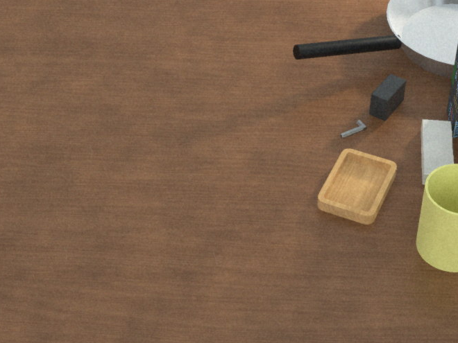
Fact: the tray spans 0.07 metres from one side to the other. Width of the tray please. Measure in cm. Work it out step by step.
Real size = 7.0 cm (your figure)
No estimate is needed, so the answer is 7.0 cm.
